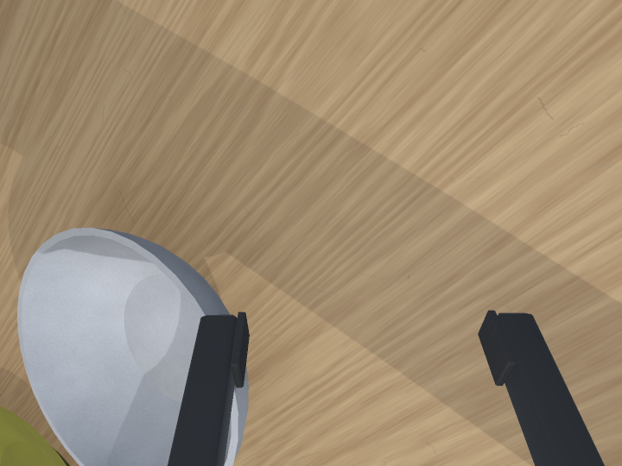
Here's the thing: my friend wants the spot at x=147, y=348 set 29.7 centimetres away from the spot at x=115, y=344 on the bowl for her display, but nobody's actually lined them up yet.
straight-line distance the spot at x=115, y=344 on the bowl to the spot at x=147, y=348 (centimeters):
1.9
